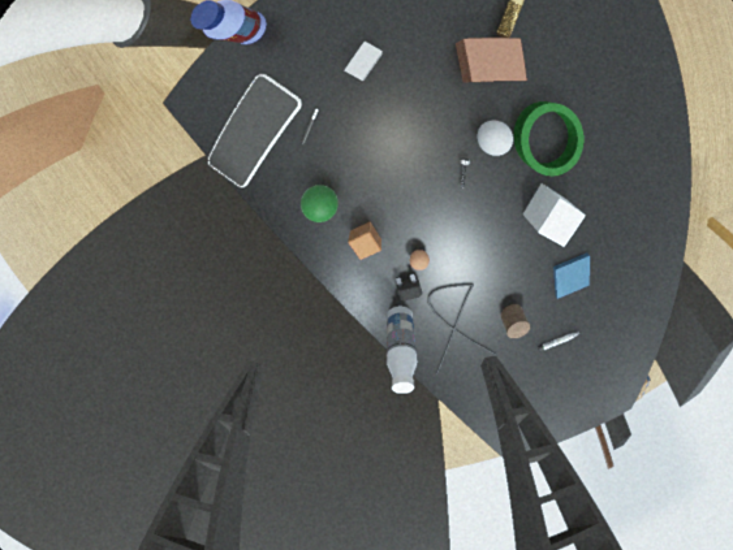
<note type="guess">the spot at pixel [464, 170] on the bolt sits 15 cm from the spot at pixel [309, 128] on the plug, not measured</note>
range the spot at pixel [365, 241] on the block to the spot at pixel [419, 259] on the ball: 8 cm.
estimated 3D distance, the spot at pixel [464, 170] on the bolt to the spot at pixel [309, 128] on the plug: 20 cm.
